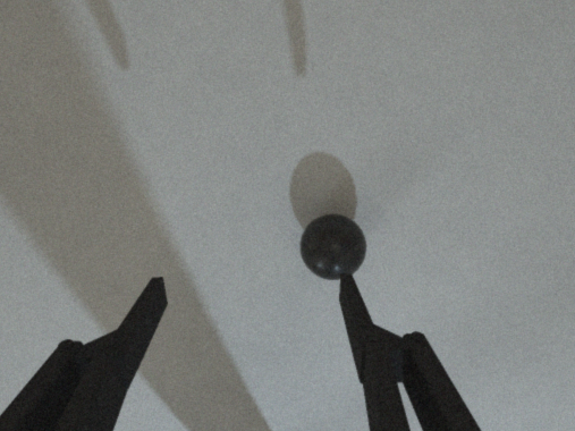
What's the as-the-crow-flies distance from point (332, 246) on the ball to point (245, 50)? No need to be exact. 0.12 m
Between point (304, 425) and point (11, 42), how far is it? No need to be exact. 0.37 m
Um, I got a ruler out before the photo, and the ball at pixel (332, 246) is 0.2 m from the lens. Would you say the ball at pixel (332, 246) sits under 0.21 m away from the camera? yes
